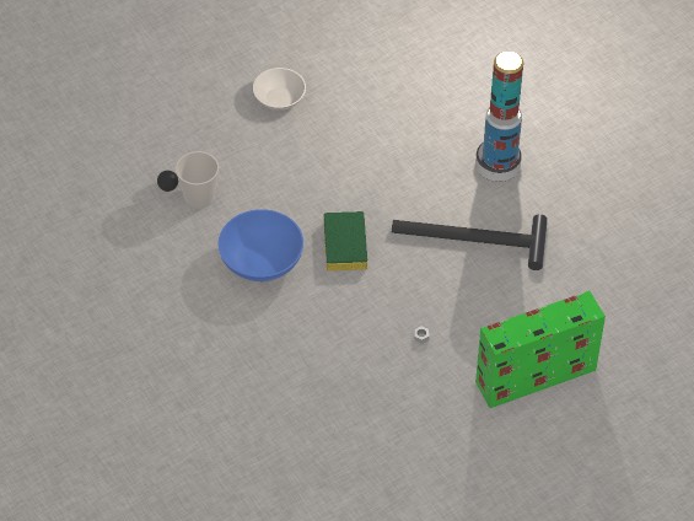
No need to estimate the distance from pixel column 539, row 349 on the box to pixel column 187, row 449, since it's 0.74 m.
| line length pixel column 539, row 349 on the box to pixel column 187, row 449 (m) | 0.74 |
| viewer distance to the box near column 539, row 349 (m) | 4.32 |
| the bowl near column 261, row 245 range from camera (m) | 4.67 |
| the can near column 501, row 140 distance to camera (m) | 4.67 |
